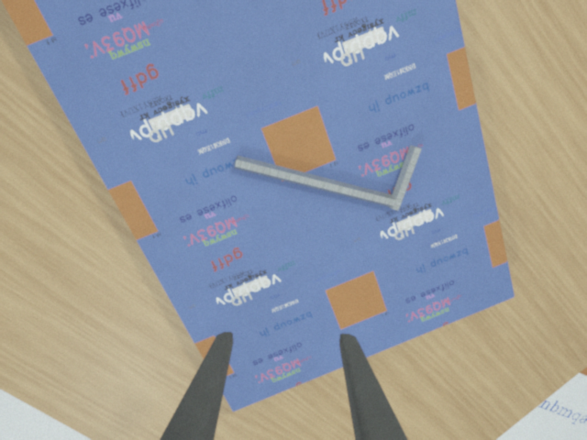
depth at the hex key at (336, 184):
0.192 meters
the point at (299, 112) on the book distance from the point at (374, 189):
0.051 meters
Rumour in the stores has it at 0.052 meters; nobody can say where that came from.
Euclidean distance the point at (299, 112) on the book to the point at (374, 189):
0.051 meters
